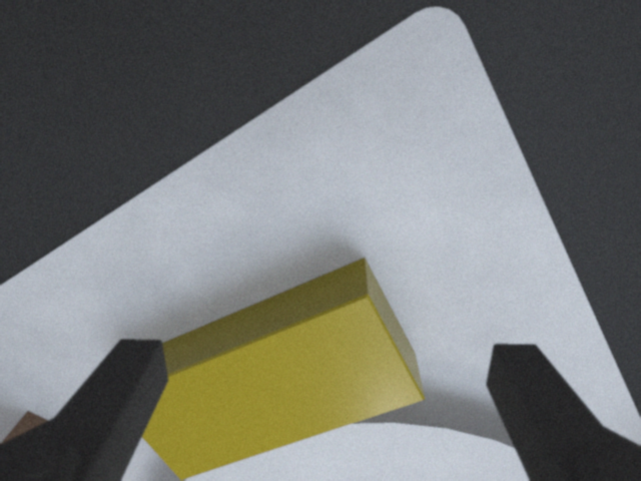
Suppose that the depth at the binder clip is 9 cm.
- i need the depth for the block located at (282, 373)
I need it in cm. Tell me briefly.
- The depth is 16.8 cm.
